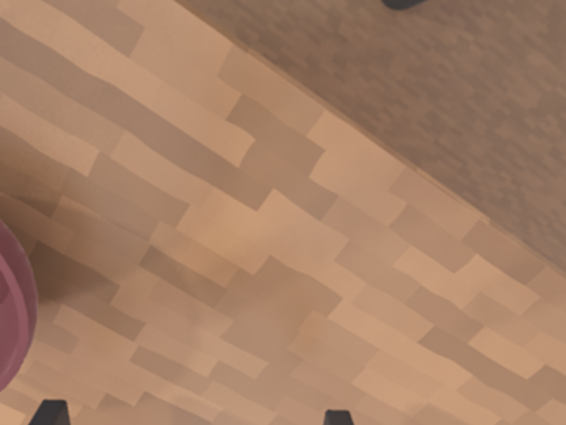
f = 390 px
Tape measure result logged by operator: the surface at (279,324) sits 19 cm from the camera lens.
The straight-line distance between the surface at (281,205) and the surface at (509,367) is 15 cm.
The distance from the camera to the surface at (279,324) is 19 cm.
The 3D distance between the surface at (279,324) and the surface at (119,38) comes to 14 cm.
